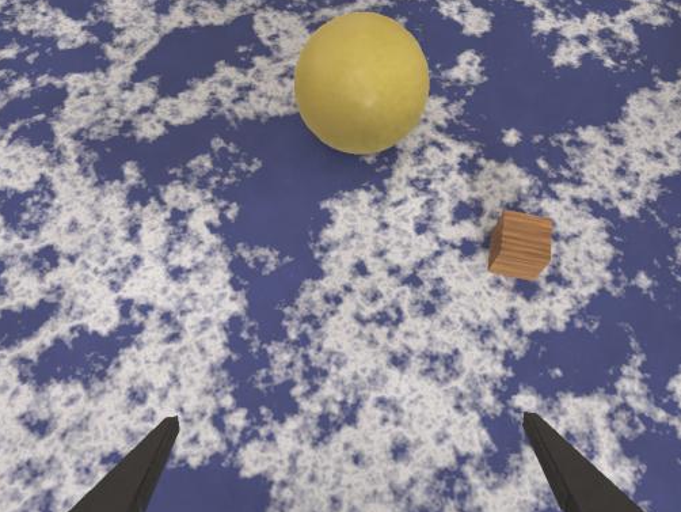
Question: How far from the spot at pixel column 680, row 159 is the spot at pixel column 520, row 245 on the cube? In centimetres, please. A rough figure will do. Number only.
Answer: 11

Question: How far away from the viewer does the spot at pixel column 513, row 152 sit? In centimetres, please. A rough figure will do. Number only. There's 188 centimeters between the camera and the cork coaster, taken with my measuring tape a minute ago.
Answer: 26

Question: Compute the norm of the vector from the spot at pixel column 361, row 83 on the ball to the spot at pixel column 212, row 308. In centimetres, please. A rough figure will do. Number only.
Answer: 10

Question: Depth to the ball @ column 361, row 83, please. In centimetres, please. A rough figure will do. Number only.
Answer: 21

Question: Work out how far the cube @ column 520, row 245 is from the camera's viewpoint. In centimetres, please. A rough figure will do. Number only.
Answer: 21

